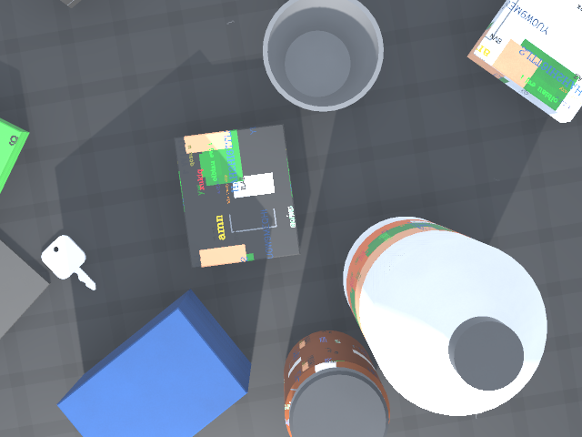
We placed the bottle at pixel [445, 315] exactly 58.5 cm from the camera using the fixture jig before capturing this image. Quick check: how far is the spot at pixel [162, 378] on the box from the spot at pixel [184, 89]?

Approximately 24.2 cm

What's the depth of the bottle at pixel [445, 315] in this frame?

58.5 cm

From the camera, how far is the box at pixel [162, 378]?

Approximately 79.5 cm

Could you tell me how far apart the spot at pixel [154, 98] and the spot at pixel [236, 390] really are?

Approximately 25.3 cm

